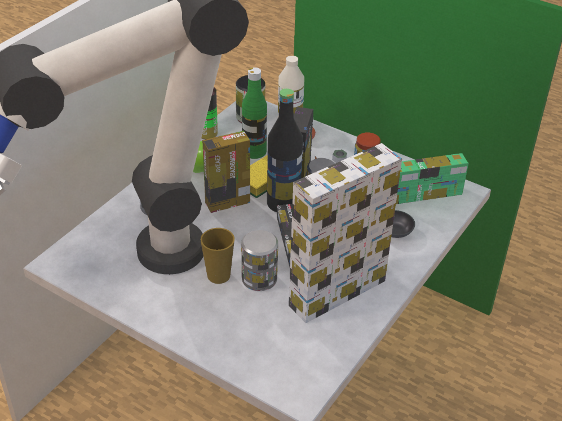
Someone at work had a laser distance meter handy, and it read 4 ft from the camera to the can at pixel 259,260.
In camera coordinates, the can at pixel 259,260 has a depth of 4 ft.
